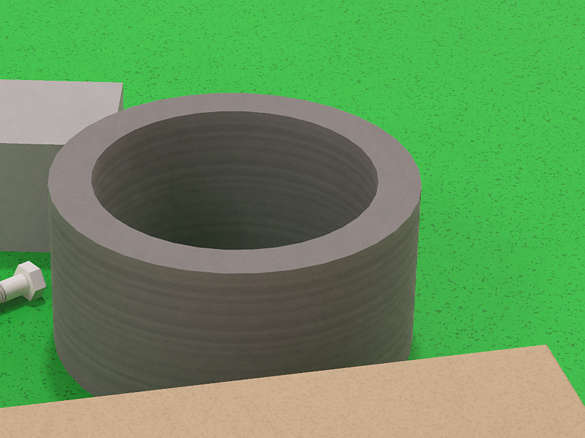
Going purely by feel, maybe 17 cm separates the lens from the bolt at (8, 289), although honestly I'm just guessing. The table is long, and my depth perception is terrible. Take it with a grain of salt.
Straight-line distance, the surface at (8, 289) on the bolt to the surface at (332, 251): 10.7 cm.
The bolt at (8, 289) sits 60.4 cm from the camera.
